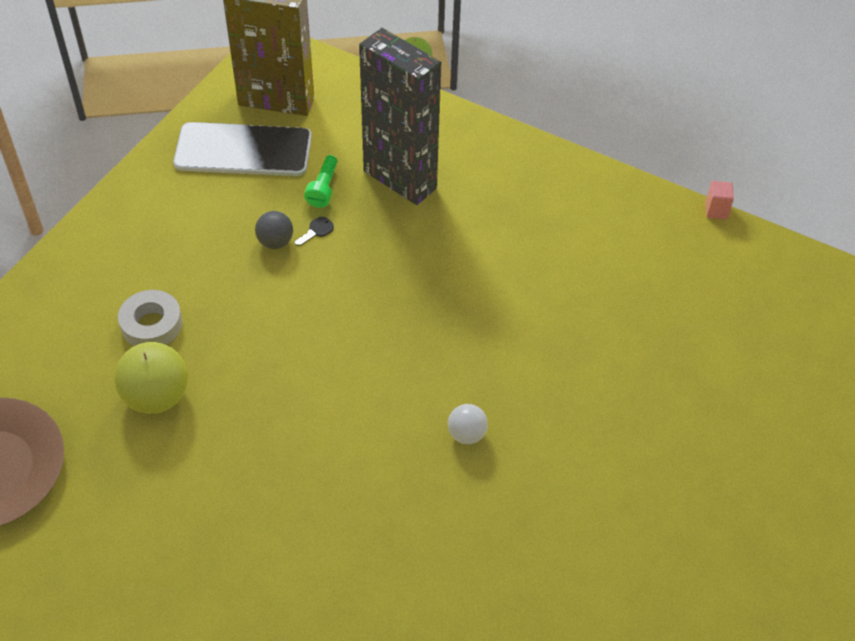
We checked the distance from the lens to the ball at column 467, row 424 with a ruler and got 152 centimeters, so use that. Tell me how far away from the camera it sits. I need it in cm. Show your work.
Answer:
Depth ≈ 152.0 cm (from the question)
No estimate is needed, so the answer is 152.0 cm.
